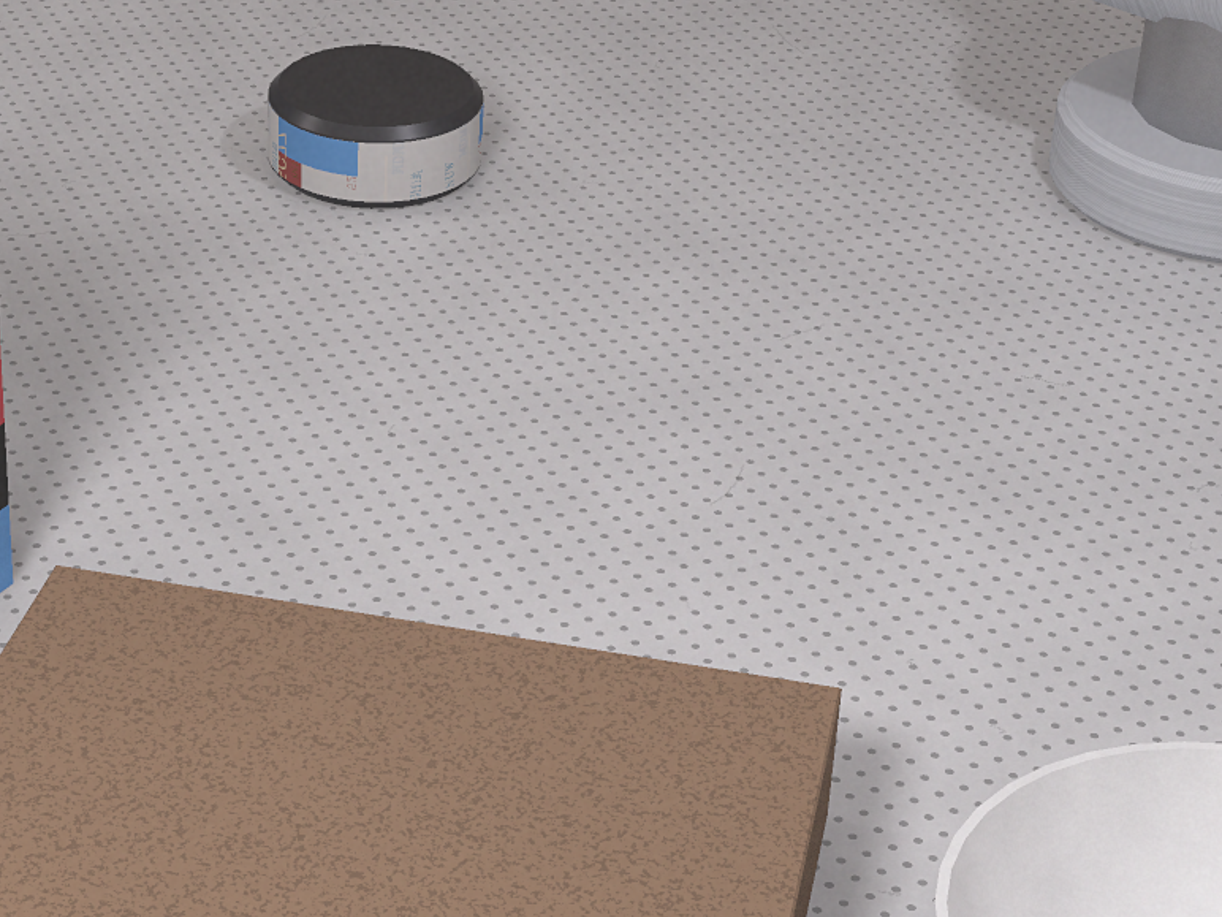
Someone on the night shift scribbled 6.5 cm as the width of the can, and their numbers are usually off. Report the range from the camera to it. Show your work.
Actual size ≈ 8.3 cm
Endpoints: (268, 126), (481, 126)
Apparent size = 481 - 268 = 213 px
Focal length ≈ 3080 px
Depth = focal length × actual size / apparent size = 3080 × 8.3 / 213 = 120.0 cm
